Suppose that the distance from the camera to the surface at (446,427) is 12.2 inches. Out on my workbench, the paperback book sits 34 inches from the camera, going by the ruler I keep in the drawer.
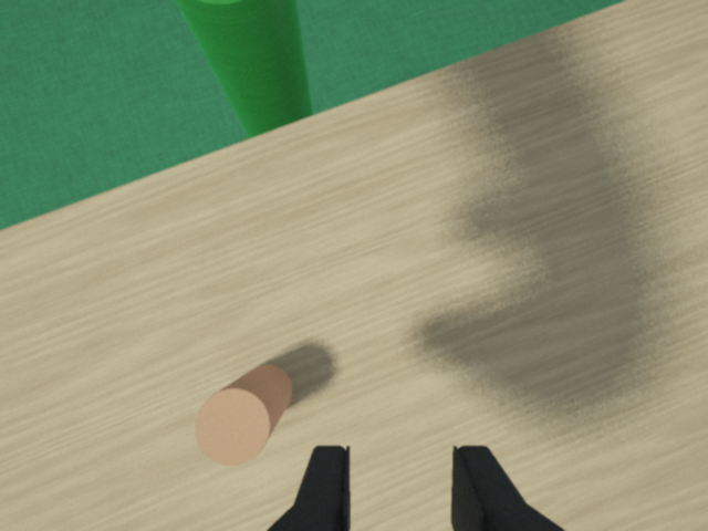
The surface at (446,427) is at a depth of 12.2 inches.
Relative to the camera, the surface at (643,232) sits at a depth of 13 inches.
